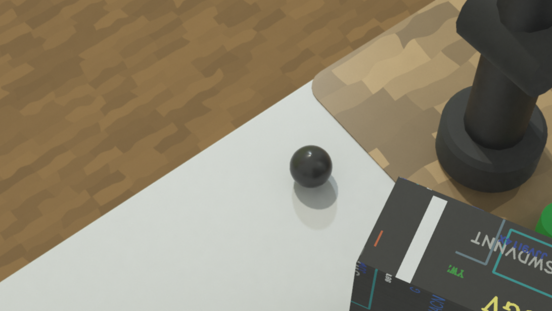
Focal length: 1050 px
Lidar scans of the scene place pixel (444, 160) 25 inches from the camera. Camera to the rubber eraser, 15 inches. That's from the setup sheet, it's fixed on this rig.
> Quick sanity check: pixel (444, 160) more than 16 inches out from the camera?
Yes
